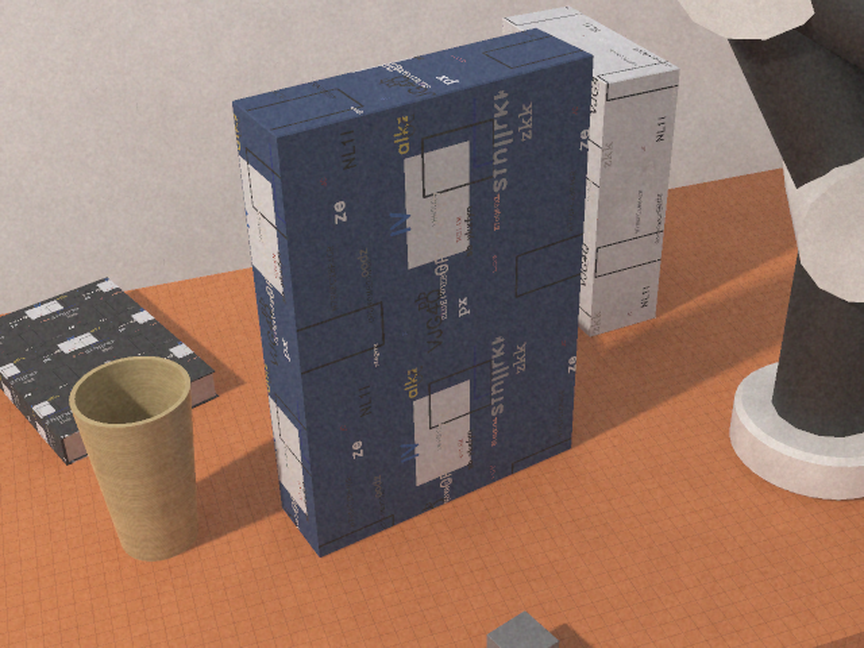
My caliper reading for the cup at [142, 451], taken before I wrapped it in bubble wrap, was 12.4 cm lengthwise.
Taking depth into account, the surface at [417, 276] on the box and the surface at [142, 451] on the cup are 18.4 cm apart.
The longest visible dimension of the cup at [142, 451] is 12.4 cm.
